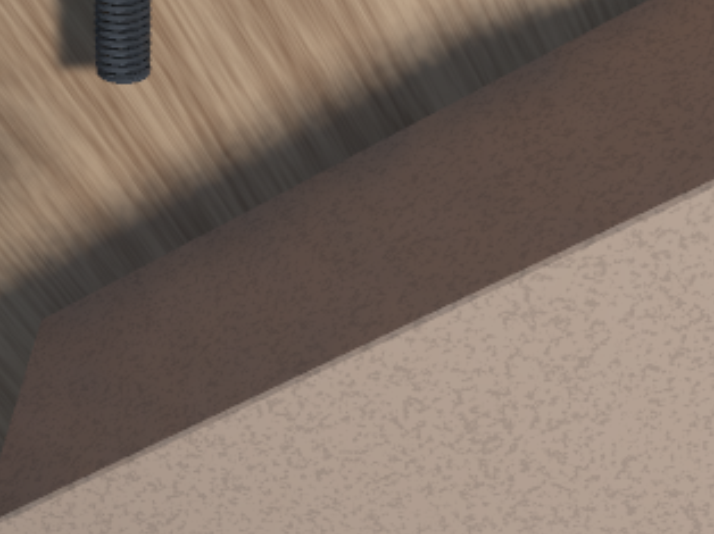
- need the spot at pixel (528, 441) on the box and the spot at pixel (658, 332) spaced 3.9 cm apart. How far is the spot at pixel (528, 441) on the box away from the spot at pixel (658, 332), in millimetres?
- about 33 mm
